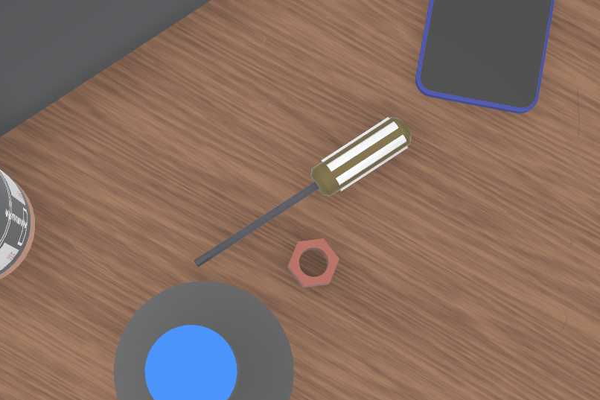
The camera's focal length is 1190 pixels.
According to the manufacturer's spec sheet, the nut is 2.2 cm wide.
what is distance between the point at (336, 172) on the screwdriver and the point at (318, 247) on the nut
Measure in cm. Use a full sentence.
The Euclidean distance from the point at (336, 172) on the screwdriver to the point at (318, 247) on the nut measures 3.8 cm.
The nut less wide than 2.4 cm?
yes
